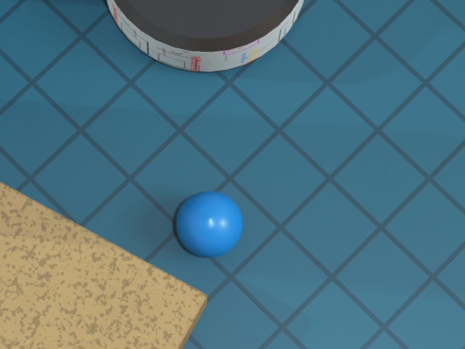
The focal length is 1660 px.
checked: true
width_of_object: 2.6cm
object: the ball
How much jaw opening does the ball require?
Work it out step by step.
Real size ≈ 2.6 cm, as given
There's nothing to calculate: the width is 2.6 cm.
